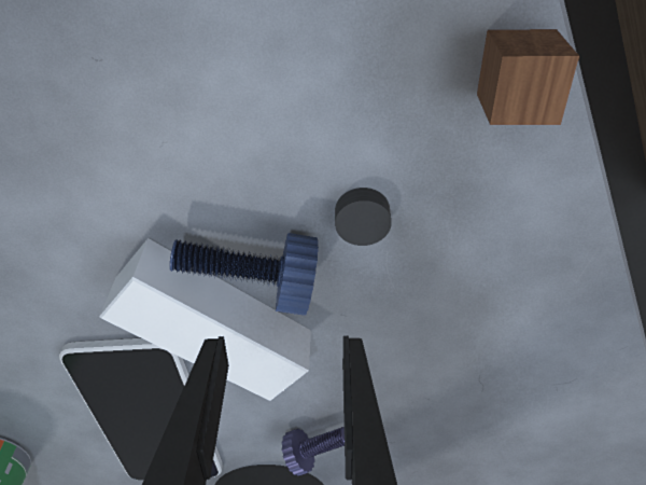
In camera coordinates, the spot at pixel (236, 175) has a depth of 272 mm.
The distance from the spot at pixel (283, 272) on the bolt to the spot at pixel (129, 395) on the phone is 165 mm.
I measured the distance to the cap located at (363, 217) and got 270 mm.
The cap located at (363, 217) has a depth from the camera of 270 mm.
